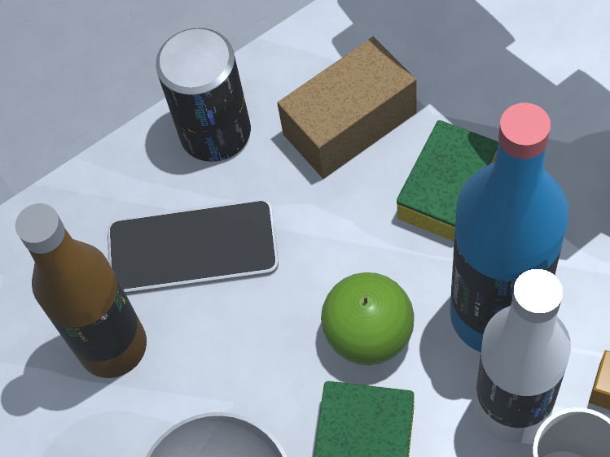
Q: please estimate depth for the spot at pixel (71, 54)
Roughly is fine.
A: 218 cm
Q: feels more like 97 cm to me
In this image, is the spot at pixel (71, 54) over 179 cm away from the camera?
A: yes
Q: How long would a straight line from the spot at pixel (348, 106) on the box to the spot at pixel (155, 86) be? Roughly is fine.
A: 114 cm
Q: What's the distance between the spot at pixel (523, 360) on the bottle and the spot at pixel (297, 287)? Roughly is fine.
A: 26 cm
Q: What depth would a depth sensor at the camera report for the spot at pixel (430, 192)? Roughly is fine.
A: 103 cm
